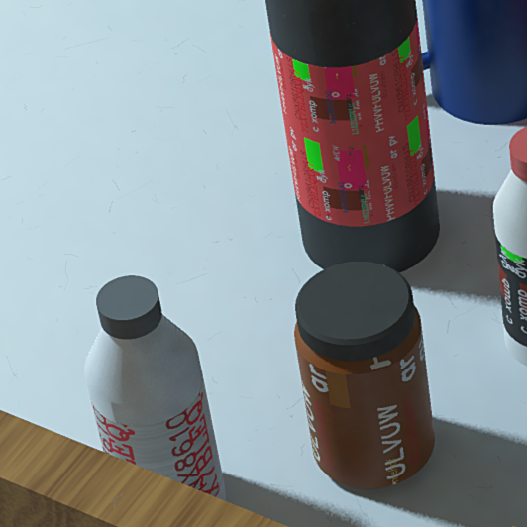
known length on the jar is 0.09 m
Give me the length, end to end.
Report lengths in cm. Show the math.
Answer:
Actual span = 9.0 cm (from the question)
Answer: 9.0 cm
